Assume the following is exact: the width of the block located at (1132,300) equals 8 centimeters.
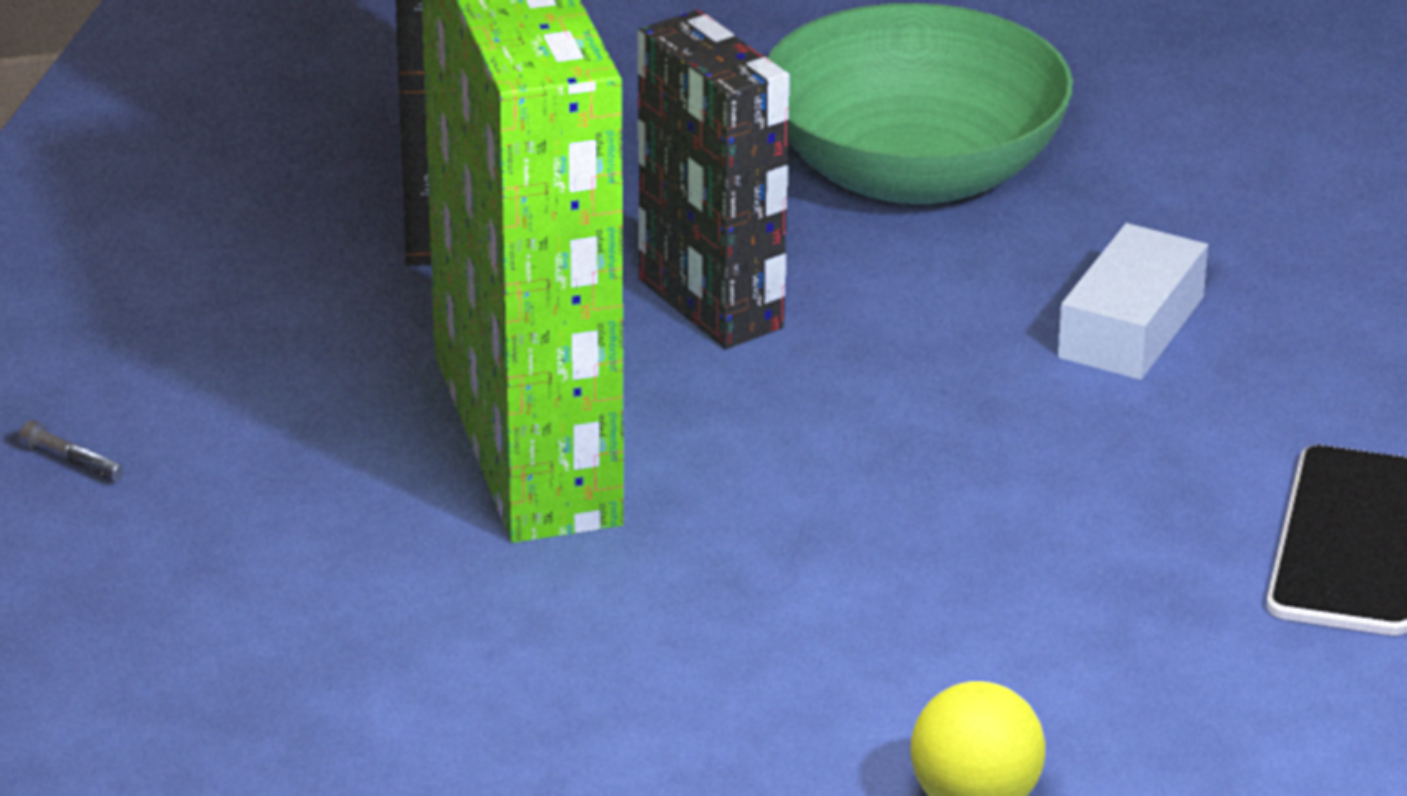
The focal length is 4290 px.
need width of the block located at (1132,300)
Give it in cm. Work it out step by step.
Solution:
Actual size = 8.0 cm (your figure)
So the width is 8.0 cm.
